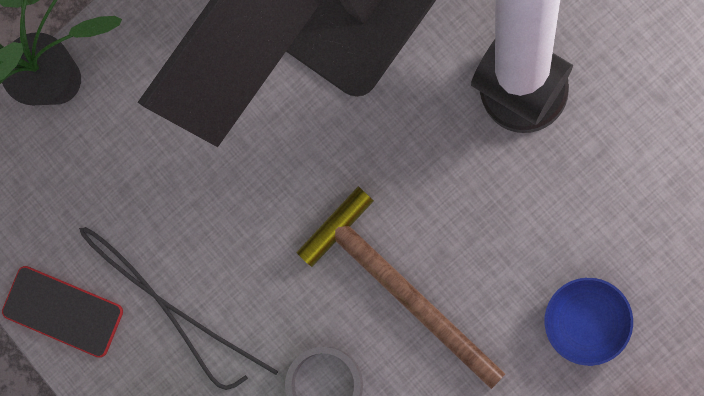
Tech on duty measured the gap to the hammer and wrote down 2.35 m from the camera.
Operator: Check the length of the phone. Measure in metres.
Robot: Along its longest axis, the phone measures 0.18 m.
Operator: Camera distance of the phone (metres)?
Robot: Along the camera's viewing axis, the phone is 2.44 m out.
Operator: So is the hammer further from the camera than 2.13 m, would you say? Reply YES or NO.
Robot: YES.
